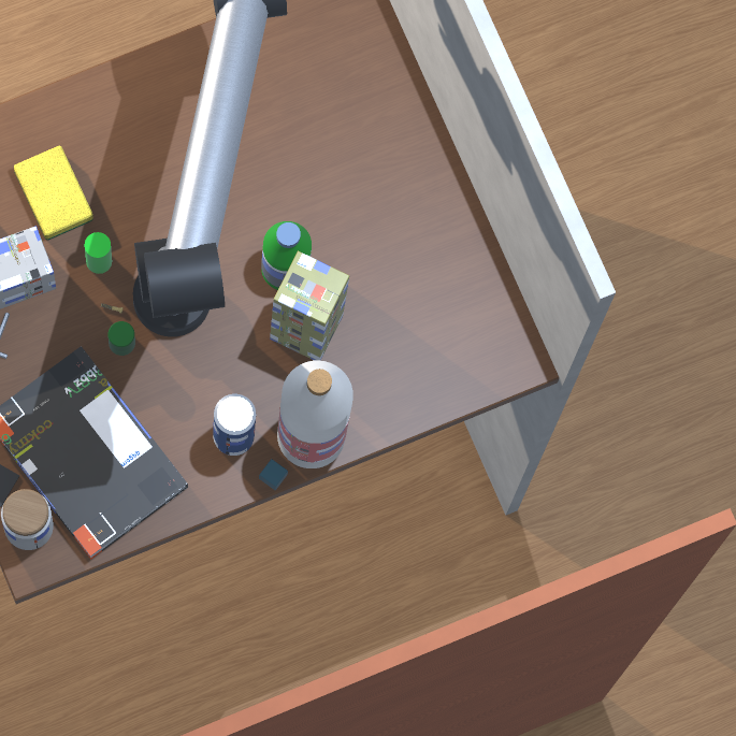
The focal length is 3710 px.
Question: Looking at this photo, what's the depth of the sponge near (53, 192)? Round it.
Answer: 4.8m, roughly.

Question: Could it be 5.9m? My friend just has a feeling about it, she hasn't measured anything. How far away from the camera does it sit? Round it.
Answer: It's about 4.8m away.

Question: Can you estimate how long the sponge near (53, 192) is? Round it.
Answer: Around 0.1m long.

